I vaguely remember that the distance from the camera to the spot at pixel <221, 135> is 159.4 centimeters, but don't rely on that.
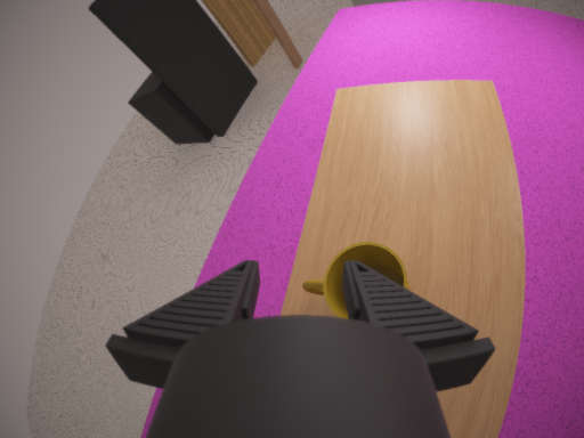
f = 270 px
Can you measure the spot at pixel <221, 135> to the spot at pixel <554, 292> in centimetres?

About 223.5 centimeters

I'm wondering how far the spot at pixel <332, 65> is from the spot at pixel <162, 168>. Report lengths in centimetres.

About 230.5 centimeters

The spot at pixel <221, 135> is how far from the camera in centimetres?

About 210.6 centimeters

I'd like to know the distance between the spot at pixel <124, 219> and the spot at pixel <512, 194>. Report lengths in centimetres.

About 288.4 centimeters

